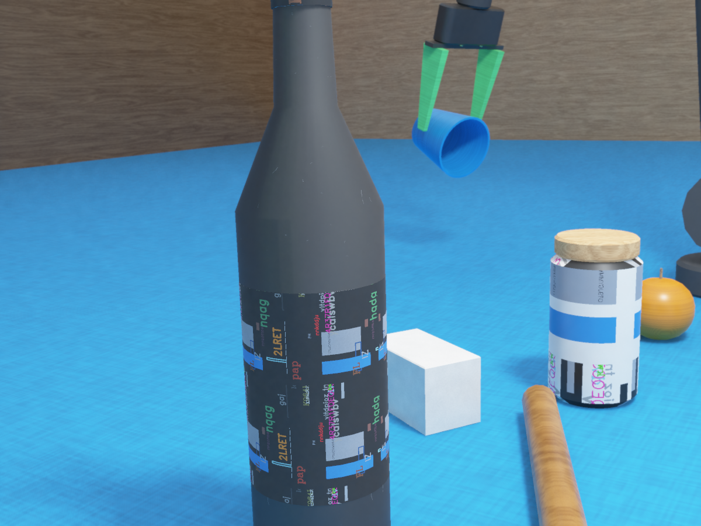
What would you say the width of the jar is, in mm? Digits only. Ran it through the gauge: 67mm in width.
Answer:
67
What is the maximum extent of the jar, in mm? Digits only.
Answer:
137
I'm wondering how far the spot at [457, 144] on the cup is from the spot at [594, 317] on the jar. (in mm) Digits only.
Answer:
616
